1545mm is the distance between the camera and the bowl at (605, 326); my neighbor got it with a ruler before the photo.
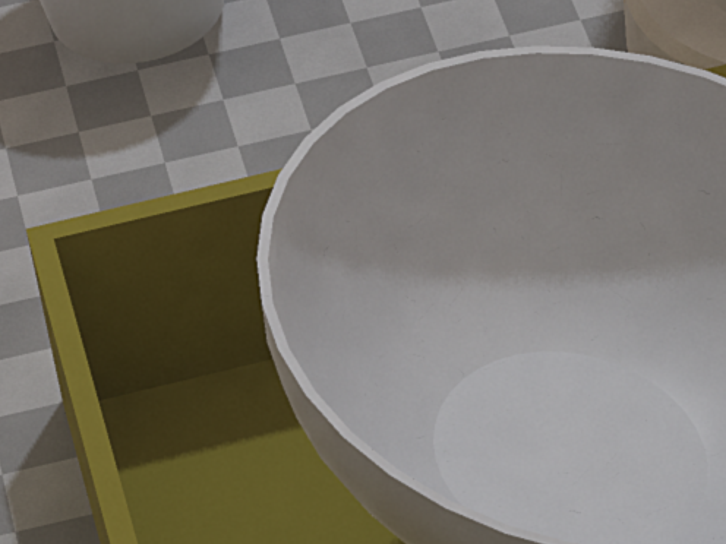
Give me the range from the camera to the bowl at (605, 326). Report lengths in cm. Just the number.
154.5
